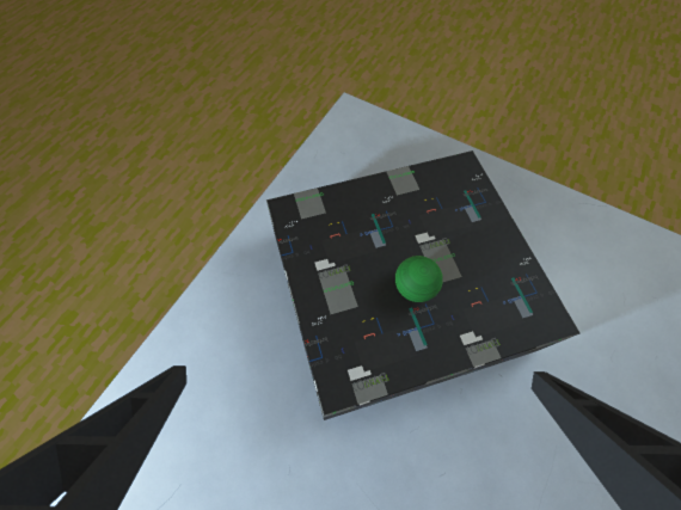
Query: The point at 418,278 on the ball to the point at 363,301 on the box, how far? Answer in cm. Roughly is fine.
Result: 6cm.
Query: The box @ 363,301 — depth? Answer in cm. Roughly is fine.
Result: 34cm.
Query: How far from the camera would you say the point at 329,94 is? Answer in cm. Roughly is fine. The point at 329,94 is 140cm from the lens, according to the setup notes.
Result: 140cm.
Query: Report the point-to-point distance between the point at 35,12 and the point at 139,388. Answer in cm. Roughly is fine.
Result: 218cm.
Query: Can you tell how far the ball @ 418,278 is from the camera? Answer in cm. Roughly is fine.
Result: 32cm.
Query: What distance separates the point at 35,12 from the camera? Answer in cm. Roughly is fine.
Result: 155cm.
